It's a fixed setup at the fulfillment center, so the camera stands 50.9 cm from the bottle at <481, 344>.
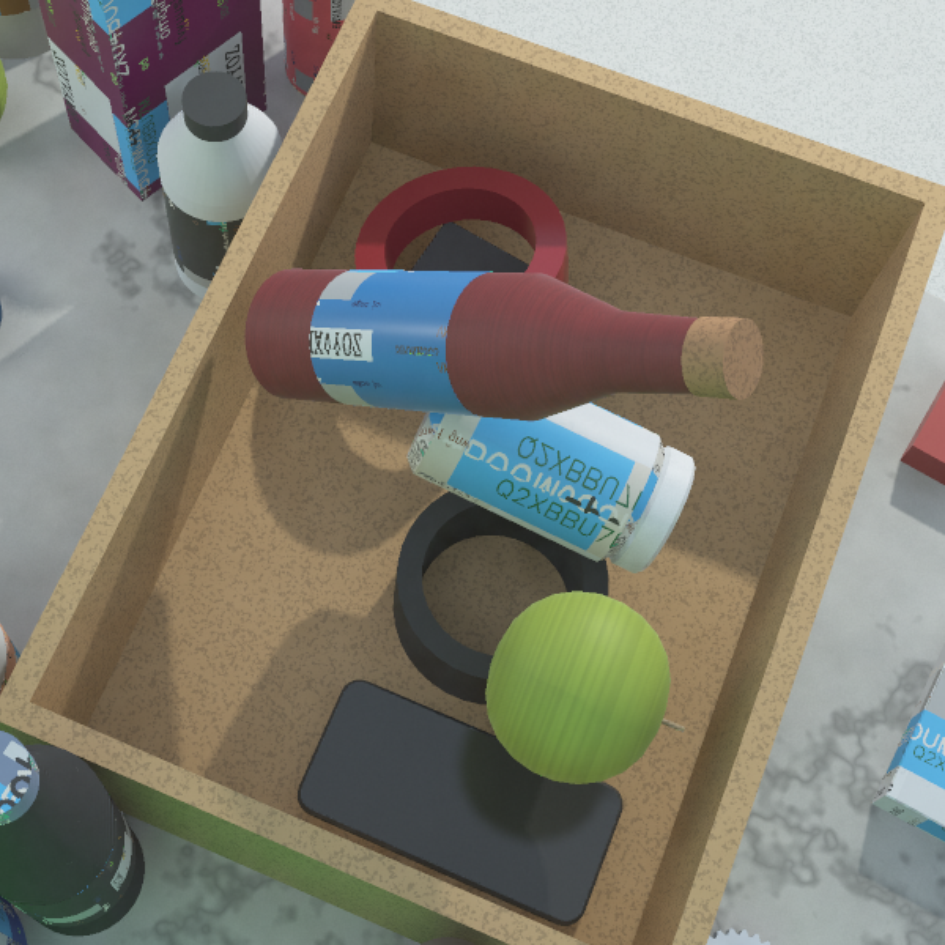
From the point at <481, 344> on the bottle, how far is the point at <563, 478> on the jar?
It comes to 7.8 cm.
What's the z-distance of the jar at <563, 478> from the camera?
That's 56.7 cm.
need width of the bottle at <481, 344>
4.5 cm wide.
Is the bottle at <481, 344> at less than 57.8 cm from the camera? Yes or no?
yes
